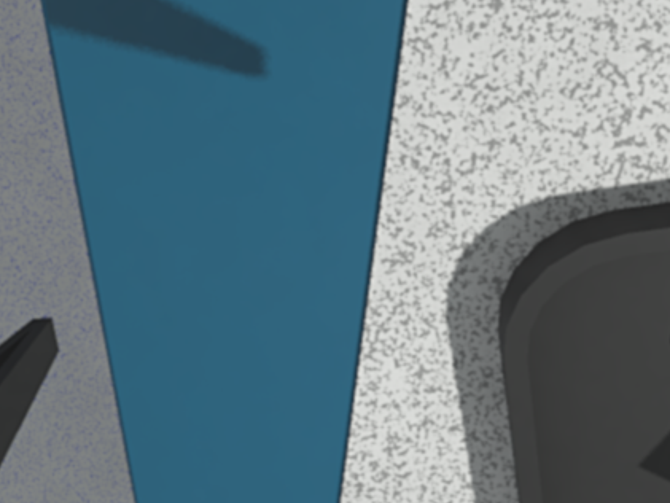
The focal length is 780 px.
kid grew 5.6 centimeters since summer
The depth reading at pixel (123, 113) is 18.4 centimeters.
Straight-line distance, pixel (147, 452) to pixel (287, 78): 12.2 centimeters.
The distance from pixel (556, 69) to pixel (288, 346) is 10 centimeters.
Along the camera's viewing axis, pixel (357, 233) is 19.5 centimeters out.
